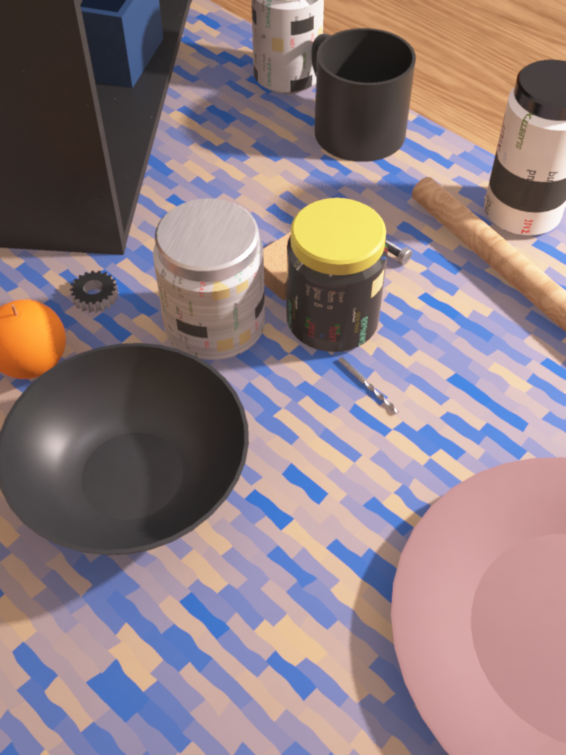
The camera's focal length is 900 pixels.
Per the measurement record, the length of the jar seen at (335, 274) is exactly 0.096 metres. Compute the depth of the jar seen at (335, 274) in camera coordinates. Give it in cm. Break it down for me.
Real size: about 9.6 cm (from the question)
Edge pixels: (337, 198), (337, 351)
Size in pixels = 351 - 198 = 153 px
Depth = focal length * real size / size in pixels = 900 * 9.6 / 153 = 56.5 cm
